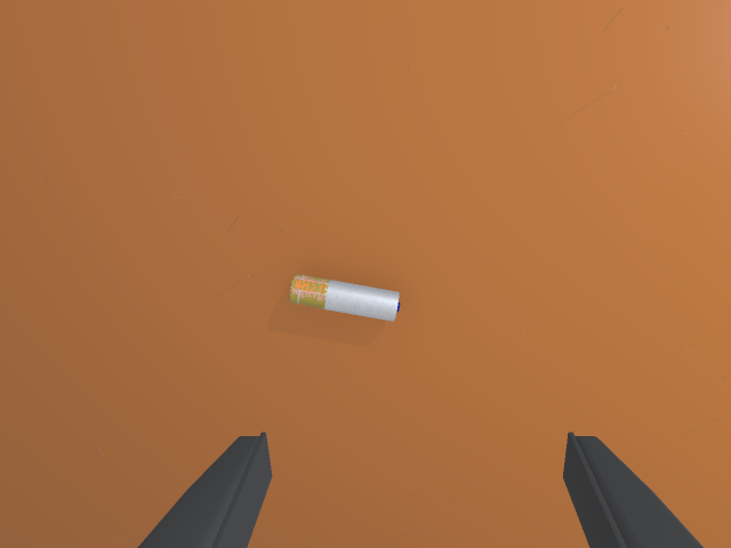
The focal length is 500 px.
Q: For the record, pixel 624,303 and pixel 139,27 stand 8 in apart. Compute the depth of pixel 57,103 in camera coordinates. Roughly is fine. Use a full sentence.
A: Along the camera's viewing axis, pixel 57,103 is 7 in out.
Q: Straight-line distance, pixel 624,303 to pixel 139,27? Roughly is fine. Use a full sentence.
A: Between pixel 624,303 and pixel 139,27, the distance is 8 in.
